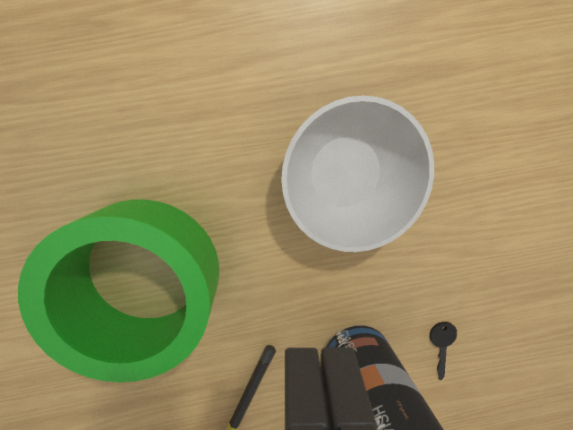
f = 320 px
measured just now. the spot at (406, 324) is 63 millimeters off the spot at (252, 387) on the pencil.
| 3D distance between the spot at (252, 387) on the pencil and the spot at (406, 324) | 63 millimeters. |
